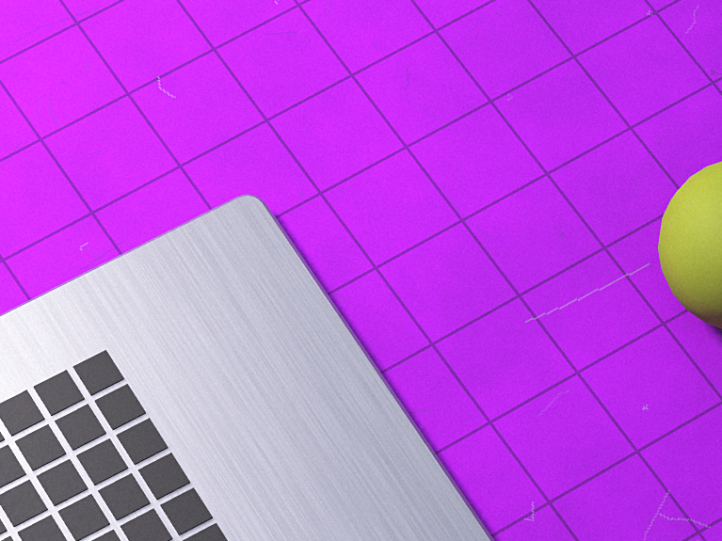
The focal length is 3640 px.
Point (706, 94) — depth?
1.63 meters.
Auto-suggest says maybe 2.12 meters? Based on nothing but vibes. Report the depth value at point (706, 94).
1.63 meters.
